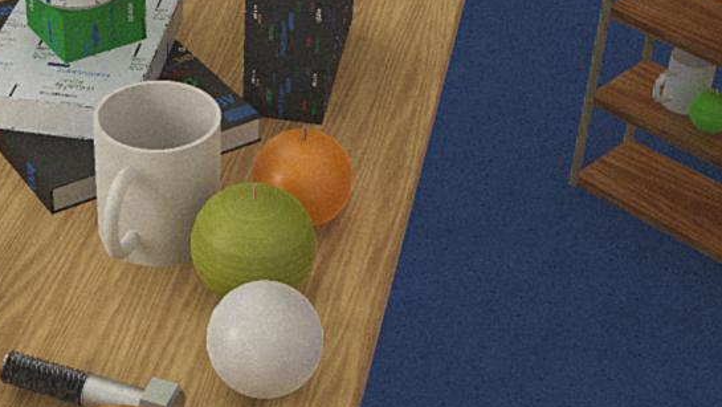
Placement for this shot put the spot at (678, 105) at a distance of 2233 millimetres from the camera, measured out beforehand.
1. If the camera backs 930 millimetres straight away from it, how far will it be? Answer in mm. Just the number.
3163
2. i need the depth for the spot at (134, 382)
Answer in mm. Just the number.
845
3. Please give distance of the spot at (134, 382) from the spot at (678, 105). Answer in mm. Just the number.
1538
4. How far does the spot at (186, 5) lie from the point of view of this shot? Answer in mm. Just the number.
1194
